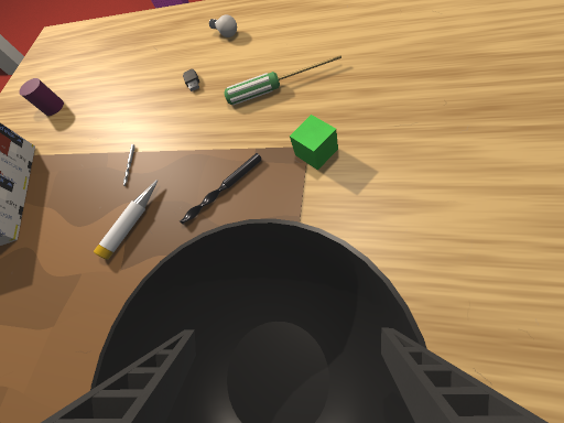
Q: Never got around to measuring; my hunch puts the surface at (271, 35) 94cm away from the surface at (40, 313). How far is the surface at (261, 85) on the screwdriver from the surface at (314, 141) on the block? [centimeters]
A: 11.7cm
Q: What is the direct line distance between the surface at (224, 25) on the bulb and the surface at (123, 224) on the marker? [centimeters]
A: Looks like 28.3cm.
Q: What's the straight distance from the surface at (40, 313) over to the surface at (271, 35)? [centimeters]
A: I get 40.7cm.
